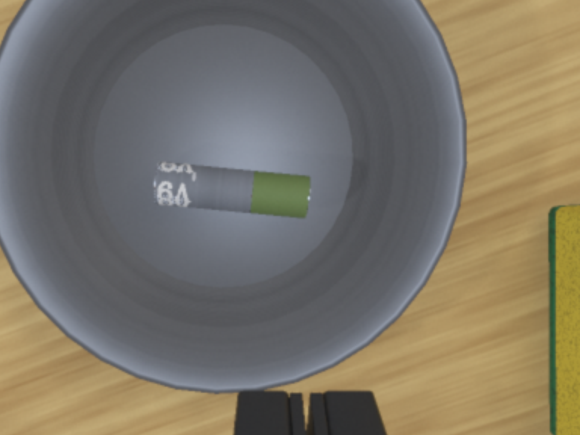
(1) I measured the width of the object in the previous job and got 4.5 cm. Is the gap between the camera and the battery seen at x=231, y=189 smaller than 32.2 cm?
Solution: Yes.
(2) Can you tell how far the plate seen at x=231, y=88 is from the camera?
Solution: 28.8 cm.
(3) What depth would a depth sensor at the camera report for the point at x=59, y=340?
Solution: 29.5 cm.
